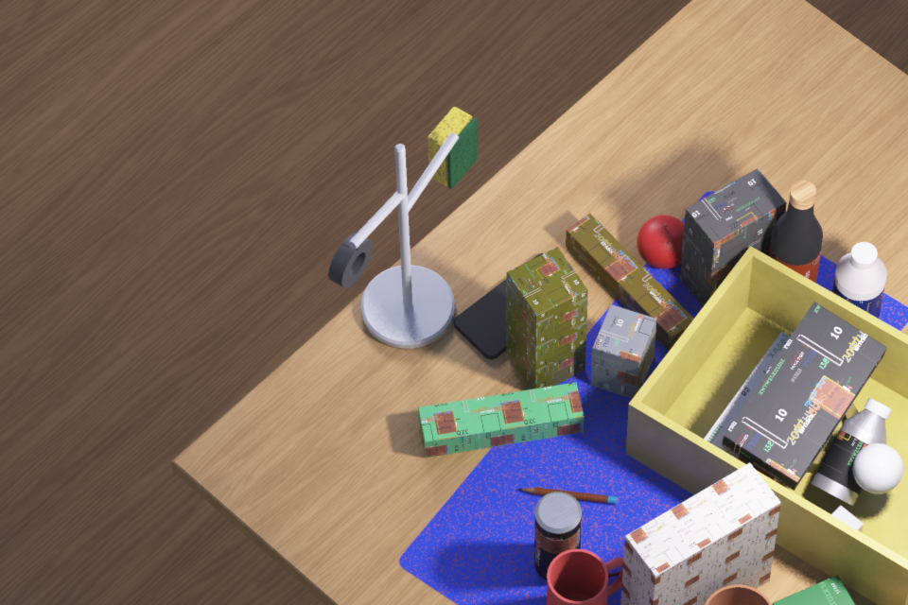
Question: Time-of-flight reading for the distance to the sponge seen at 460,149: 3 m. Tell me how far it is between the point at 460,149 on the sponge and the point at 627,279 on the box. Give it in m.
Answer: 0.2 m

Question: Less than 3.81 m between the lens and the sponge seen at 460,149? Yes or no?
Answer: Yes

